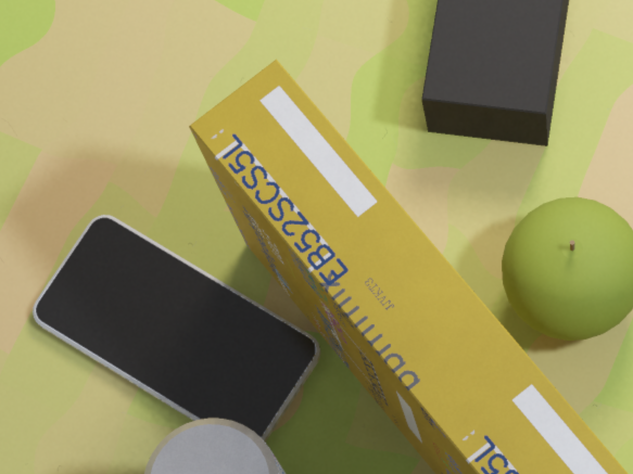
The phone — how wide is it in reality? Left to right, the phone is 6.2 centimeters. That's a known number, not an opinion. 6.2 centimeters
